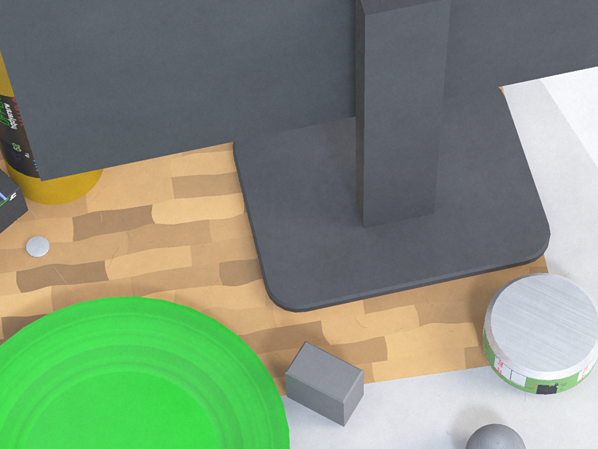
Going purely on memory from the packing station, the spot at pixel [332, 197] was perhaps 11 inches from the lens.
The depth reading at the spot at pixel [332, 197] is 51.4 inches.
